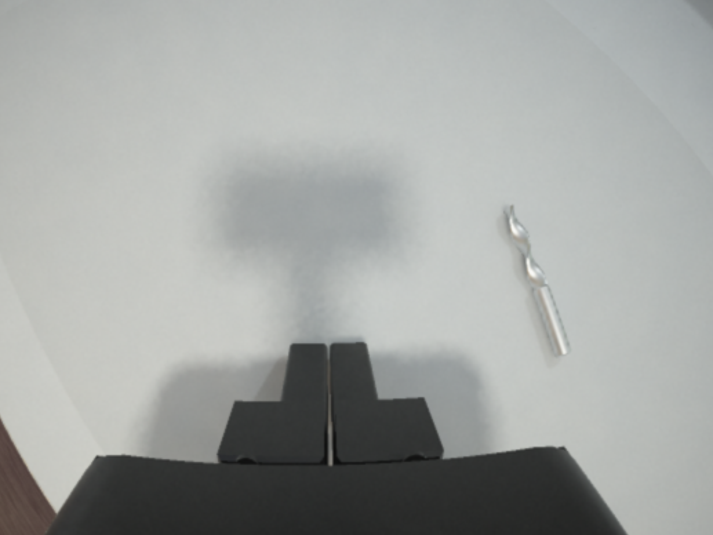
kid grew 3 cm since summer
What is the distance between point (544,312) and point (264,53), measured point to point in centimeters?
18.9

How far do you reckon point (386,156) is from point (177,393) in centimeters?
13.7

